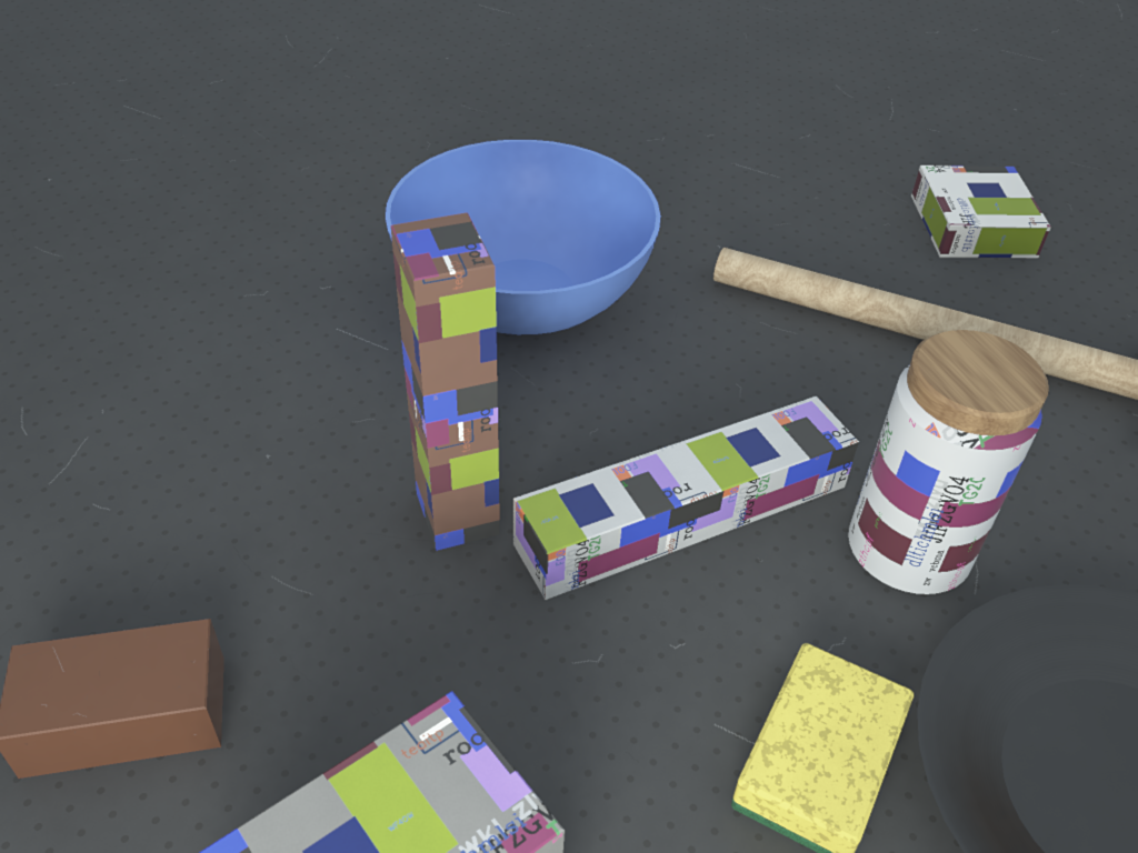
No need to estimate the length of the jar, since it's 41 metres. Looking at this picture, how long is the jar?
41 metres can't be right. It looks like about 0.146 metres.

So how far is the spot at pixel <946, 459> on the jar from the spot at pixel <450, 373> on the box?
0.243 metres.

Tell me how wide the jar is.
0.068 metres.

